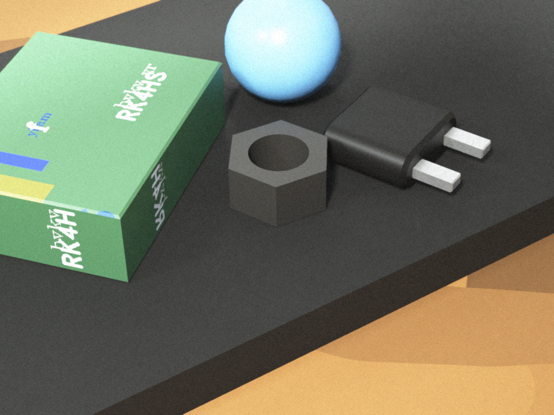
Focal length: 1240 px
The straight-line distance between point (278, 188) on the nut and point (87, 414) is 10 centimeters.
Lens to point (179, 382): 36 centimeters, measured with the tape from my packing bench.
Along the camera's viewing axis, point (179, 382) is 36 centimeters out.
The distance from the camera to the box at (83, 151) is 39 centimeters.
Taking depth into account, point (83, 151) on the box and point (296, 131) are 7 centimeters apart.
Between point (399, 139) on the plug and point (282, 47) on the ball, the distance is 5 centimeters.
